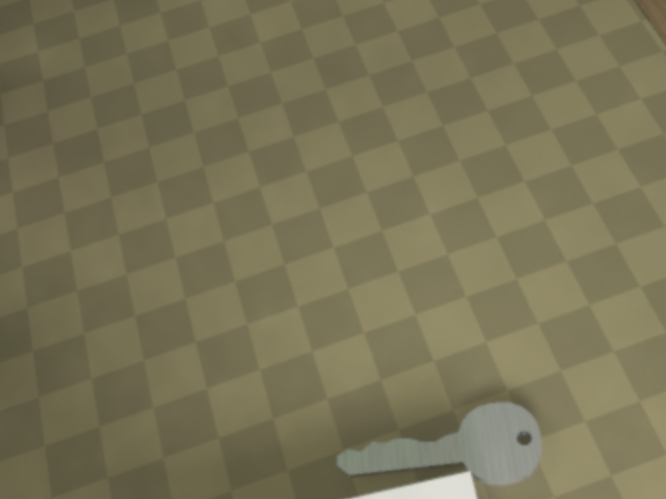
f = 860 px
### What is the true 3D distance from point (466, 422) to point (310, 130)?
118mm

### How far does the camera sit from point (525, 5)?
306mm

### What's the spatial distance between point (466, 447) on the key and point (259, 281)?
83mm

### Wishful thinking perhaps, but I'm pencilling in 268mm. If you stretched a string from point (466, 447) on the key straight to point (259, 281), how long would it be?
83mm

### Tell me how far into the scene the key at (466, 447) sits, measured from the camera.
221mm

